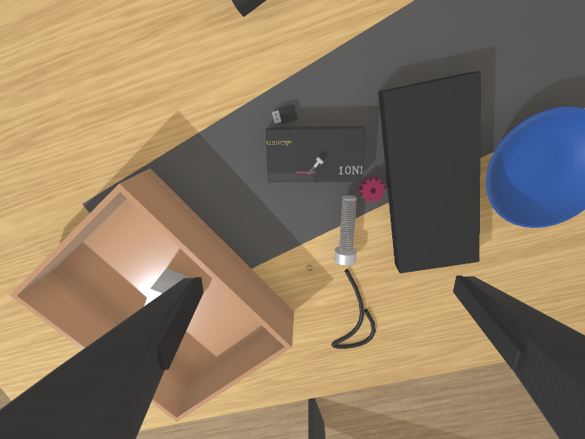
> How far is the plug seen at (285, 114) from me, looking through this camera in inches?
Around 16 inches.
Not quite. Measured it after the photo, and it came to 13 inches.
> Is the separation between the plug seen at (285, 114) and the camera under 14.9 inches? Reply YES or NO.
YES.
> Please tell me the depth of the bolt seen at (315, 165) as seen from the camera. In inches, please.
Around 12.9 inches.
